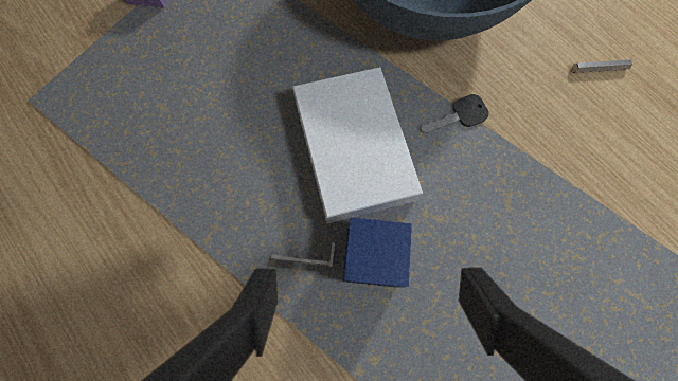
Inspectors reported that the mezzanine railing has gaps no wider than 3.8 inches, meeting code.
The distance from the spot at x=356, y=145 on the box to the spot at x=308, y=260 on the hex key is 4 inches.
